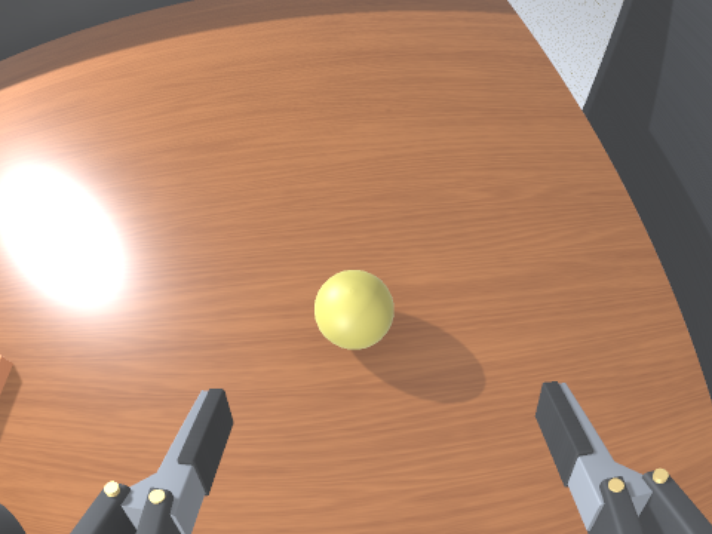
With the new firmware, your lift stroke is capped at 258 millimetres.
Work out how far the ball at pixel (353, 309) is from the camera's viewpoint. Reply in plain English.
The range from the camera to the ball at pixel (353, 309) is 215 millimetres.

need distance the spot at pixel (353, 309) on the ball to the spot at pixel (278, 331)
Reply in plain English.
The straight-line distance between the spot at pixel (353, 309) on the ball and the spot at pixel (278, 331) is 63 millimetres.

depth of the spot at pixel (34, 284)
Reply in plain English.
The distance between the lens and the spot at pixel (34, 284) is 282 millimetres.

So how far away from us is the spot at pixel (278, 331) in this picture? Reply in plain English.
The spot at pixel (278, 331) is at a depth of 255 millimetres.

